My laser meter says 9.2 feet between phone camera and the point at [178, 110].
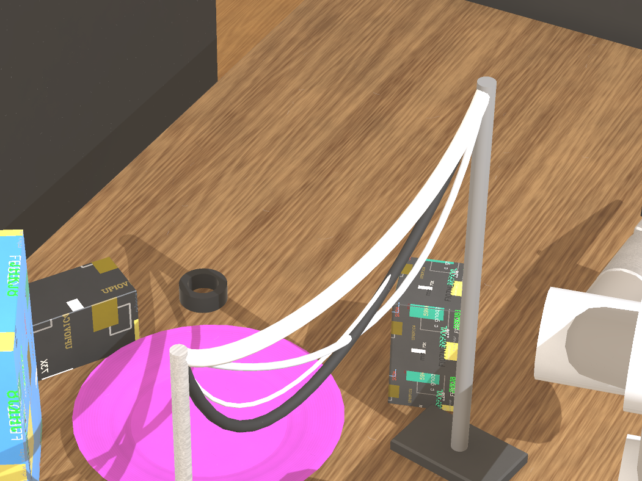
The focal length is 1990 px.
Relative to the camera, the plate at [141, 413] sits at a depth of 6.4 feet.
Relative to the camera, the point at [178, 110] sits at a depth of 9.2 feet.
